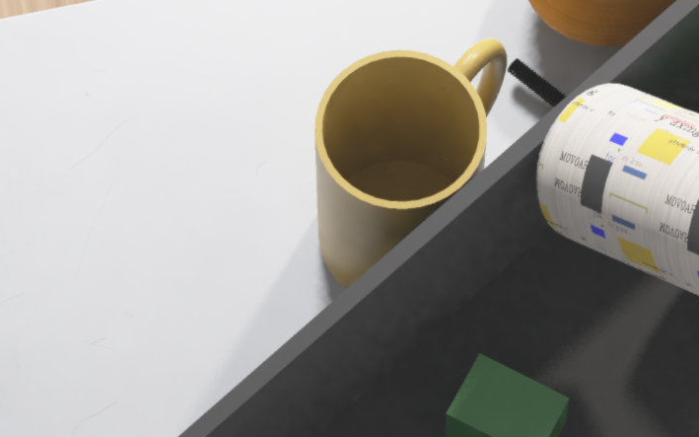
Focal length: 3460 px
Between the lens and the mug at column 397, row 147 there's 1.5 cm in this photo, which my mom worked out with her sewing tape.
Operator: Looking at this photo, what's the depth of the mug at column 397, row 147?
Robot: That 1.5 cm doesn't fit this picture. I'd estimate 1.5 m.
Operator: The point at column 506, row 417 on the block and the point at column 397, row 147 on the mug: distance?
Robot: 0.14 m
